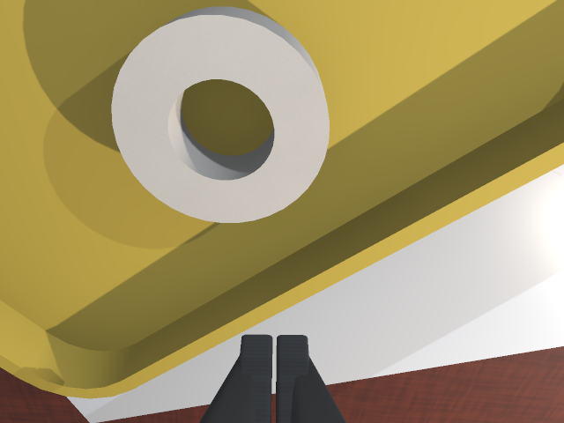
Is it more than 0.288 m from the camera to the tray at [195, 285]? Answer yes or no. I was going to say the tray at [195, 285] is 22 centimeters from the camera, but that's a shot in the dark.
no

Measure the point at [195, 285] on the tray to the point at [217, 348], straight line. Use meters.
That's roughly 0.045 m.

